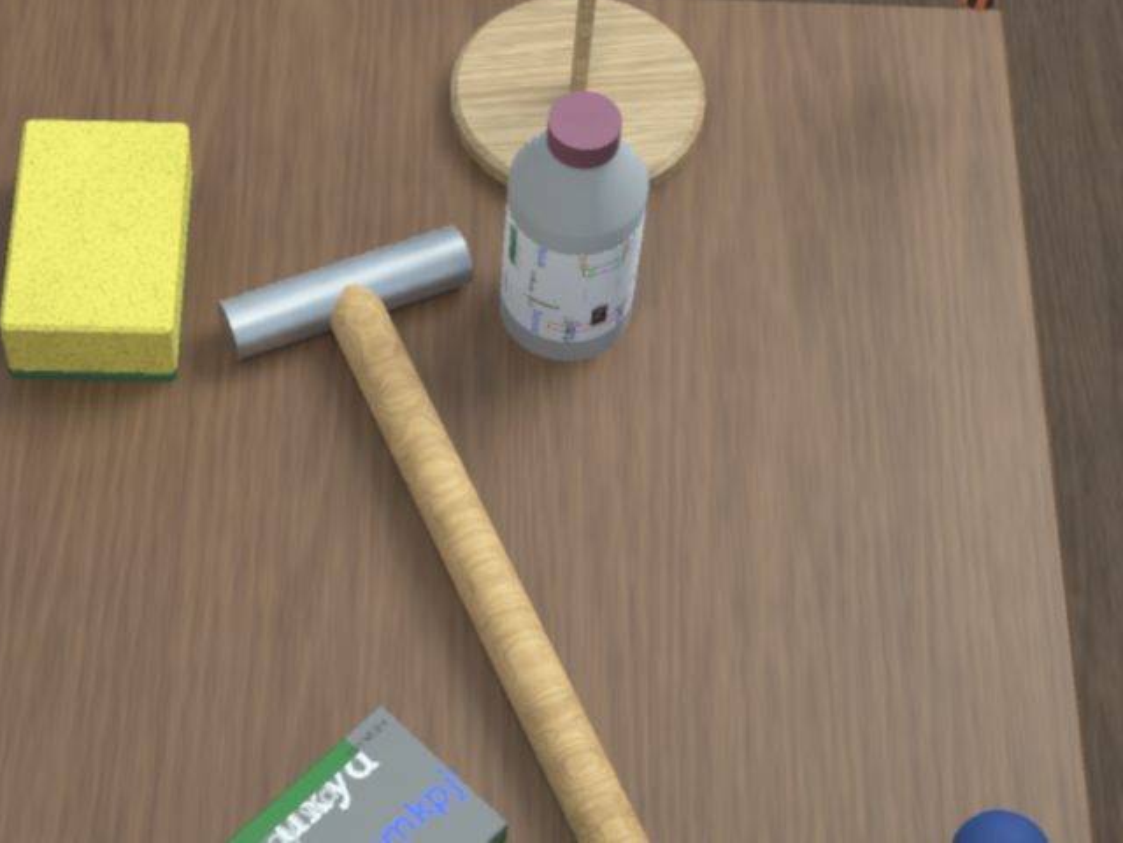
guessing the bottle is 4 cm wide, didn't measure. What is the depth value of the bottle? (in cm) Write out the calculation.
Physical size: about 5.7 cm
Opposite edges: (505, 219), (641, 231)
Size in pixels = sqrt((641 - 505)^2 + (231 - 219)^2) = 137 px
Focal length: about 2680 px
Distance from the camera = focal length * physical size / size in pixels = 2680 * 5.7 / 137 = 111.5 cm
